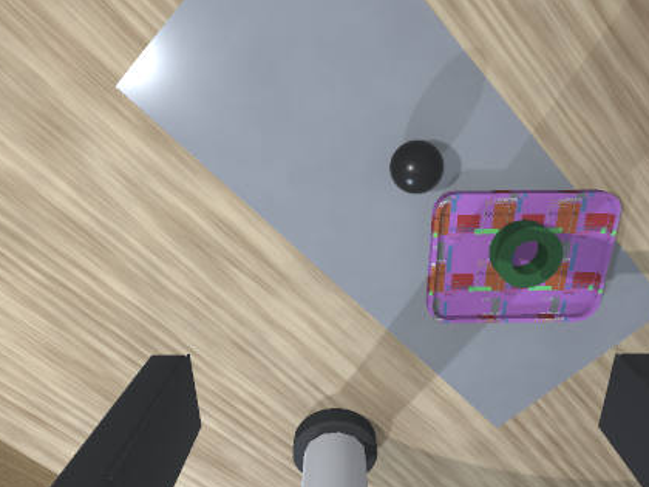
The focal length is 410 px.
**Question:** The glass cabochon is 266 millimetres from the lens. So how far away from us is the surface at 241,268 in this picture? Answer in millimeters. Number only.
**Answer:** 381

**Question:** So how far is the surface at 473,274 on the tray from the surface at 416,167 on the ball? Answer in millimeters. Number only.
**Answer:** 132

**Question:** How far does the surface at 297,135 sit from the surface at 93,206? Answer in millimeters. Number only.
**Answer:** 187

